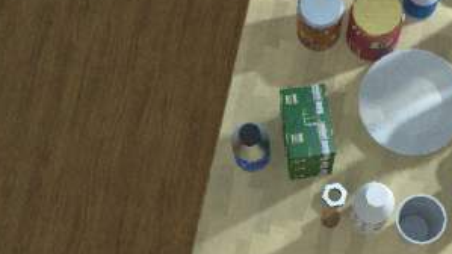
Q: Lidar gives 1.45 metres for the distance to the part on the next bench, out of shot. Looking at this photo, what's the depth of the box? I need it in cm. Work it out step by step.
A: Physical size ≈ 6.6 cm
Edges: (282, 135), (330, 128)
Size in pixels = √((330 - 282)² + (135 - 128)²) = 49 px
Focal length ≈ 1260 px
Distance = focal length × physical size / size in pixels = 1260 × 6.6 / 49 = 169.7 cm
